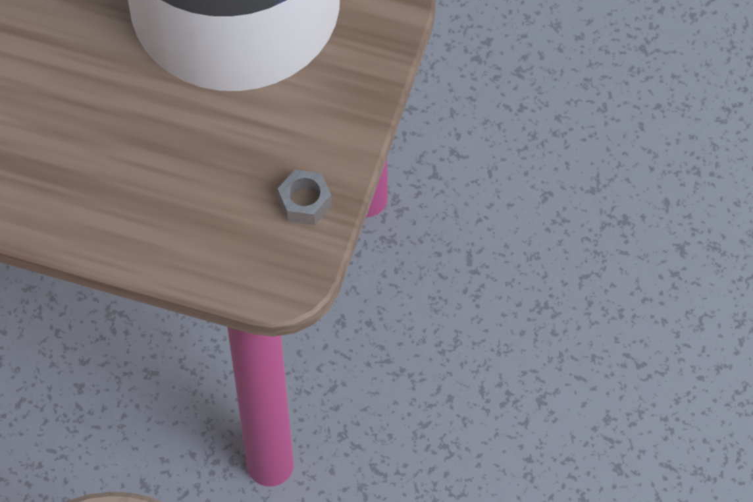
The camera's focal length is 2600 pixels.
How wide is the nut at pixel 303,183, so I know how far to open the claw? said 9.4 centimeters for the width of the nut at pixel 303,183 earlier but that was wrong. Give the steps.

Depth ≈ 70.7 cm
Opposite edges: (278, 194), (331, 200)
Size in pixels = √((331 - 278)² + (200 - 194)²) = 53 px
True size = depth · size in pixels / focal length = 70.7 · 53 / 2600 = 1.4 cm
